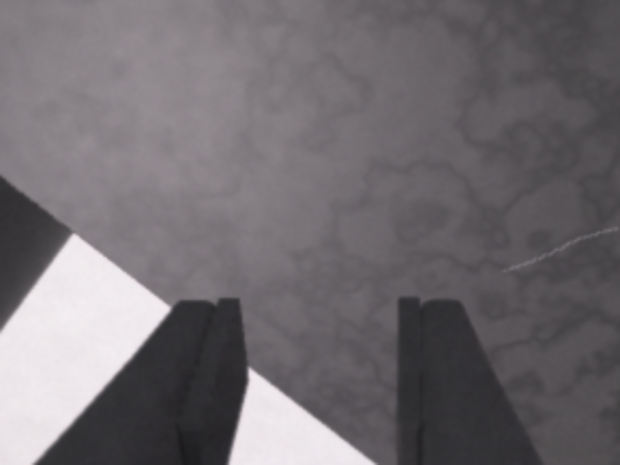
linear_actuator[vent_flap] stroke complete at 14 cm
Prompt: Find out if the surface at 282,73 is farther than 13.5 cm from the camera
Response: Yes

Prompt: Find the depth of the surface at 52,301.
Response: 140.9 cm

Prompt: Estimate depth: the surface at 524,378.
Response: 20.8 cm

